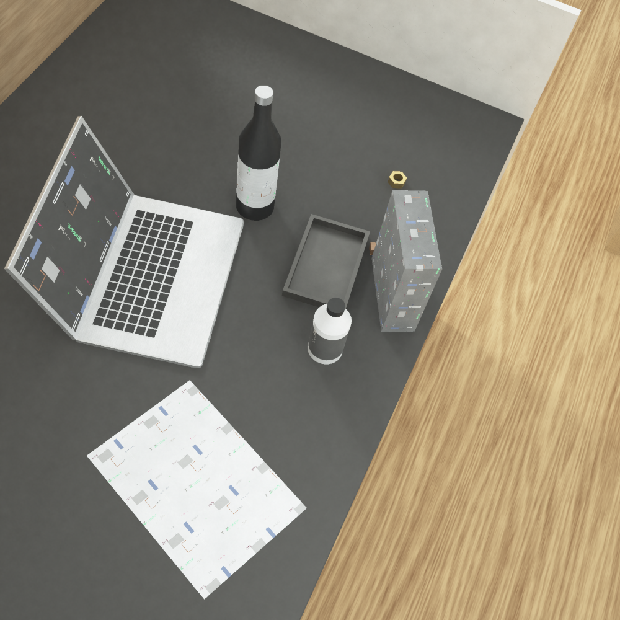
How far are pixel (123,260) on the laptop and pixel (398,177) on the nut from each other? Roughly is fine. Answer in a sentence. As the crow flies, pixel (123,260) on the laptop to pixel (398,177) on the nut is 0.6 m.
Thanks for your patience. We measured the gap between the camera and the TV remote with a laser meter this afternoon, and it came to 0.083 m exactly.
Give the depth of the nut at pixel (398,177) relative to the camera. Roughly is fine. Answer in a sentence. The camera is separated from the nut at pixel (398,177) by 1.7 m.
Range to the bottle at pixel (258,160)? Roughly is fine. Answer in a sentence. The bottle at pixel (258,160) is at a depth of 1.4 m.
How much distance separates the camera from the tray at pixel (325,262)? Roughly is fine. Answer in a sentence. The camera depth at the tray at pixel (325,262) is 1.5 m.
